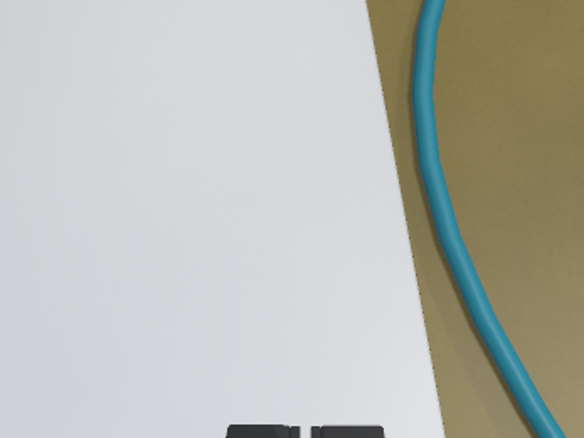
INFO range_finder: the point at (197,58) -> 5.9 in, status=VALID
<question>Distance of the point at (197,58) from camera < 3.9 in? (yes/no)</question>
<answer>no</answer>
